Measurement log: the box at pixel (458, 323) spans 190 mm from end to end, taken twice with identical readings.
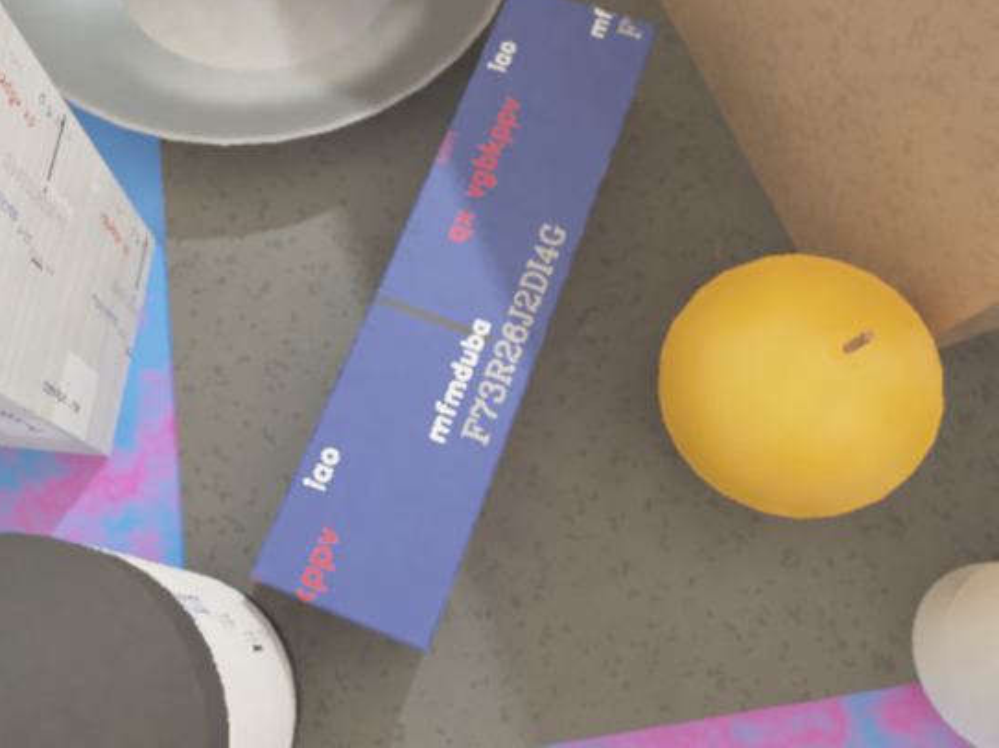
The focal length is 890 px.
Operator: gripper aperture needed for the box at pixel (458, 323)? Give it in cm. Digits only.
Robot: 4.5
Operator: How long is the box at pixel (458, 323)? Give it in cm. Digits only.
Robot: 19
